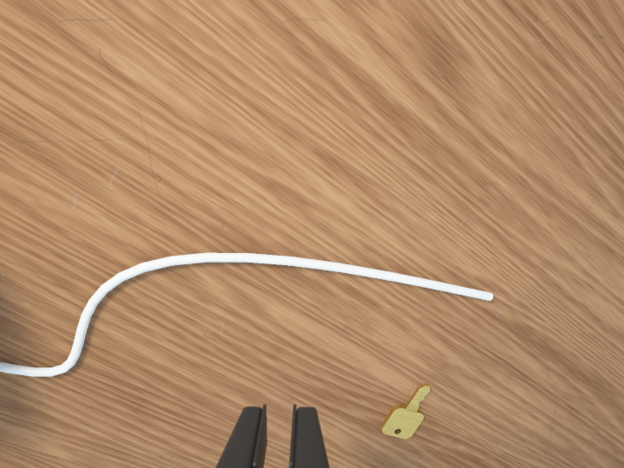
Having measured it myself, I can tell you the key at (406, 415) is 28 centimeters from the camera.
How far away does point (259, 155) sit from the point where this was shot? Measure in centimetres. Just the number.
20.7
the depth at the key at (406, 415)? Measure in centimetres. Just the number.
28
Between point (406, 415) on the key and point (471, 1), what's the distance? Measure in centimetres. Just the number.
21.3
